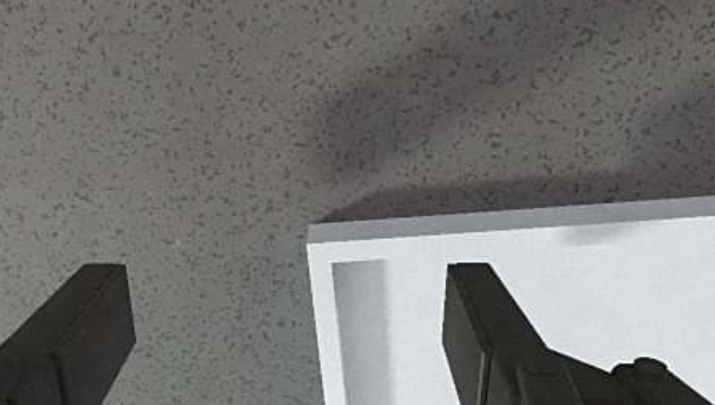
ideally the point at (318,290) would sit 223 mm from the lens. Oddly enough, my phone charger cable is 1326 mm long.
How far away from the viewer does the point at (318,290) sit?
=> about 159 mm
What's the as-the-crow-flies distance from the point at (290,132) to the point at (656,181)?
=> about 88 mm
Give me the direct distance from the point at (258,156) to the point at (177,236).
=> about 31 mm
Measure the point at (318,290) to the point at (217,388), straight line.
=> about 51 mm
